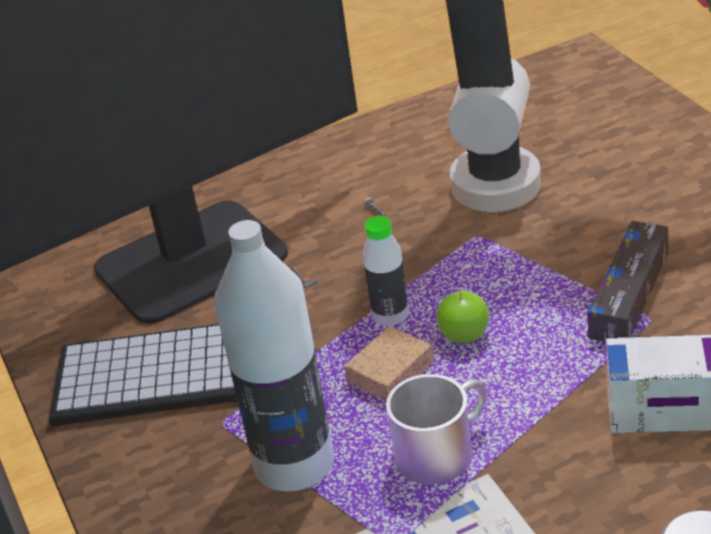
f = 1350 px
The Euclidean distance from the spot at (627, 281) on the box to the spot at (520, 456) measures 0.27 m.
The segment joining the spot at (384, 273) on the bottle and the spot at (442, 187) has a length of 0.3 m.
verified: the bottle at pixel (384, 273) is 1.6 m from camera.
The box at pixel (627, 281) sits 1.59 m from the camera.
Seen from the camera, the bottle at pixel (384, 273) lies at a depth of 1.6 m.
